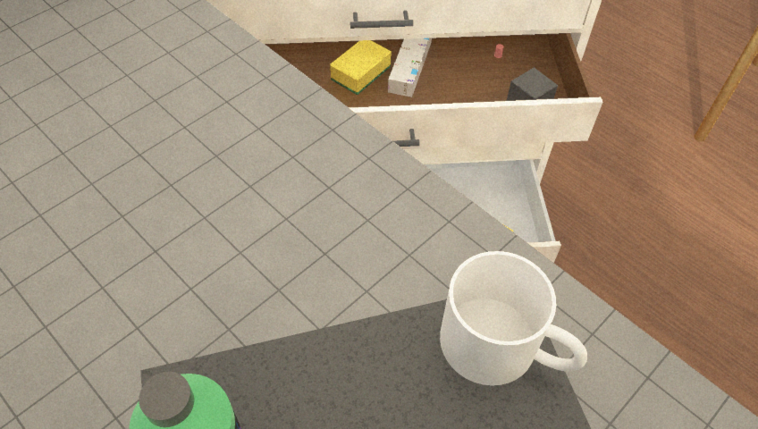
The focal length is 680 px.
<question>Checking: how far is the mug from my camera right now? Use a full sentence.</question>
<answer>The mug has a depth from the camera of 60.4 centimeters.</answer>
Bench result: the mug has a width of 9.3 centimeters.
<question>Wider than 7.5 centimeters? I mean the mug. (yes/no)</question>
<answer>yes</answer>
